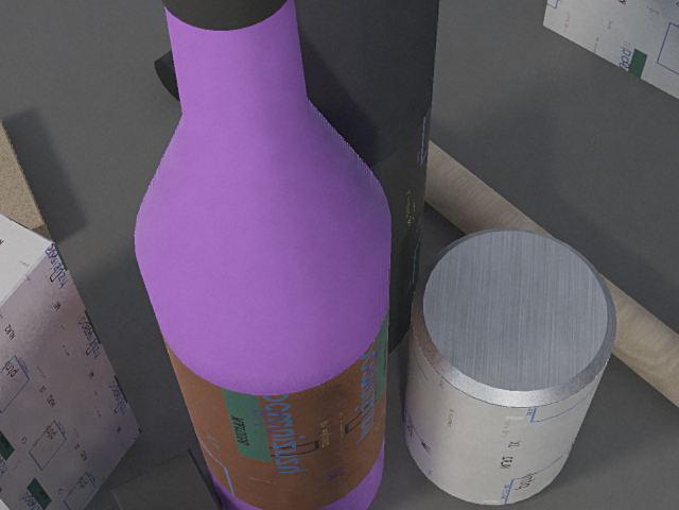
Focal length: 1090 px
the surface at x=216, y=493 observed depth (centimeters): 47.2
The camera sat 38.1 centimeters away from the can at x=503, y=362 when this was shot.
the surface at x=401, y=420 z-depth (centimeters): 48.9
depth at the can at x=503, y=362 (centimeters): 38.1
